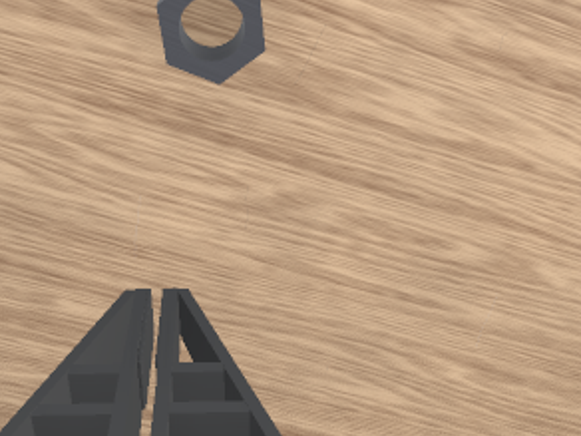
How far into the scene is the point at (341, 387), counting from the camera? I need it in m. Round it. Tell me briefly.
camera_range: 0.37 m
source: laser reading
Depth: 0.37 m.
